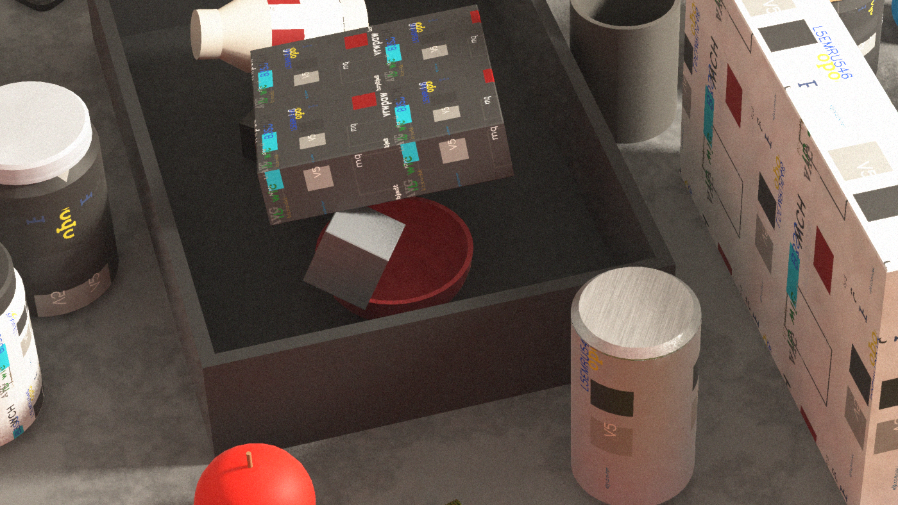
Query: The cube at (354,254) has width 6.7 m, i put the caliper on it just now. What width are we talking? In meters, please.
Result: Roughly 0.04 m. The 6.7 m figure must have the wrong number or unit.
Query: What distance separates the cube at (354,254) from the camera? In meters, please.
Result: 1.45 m.
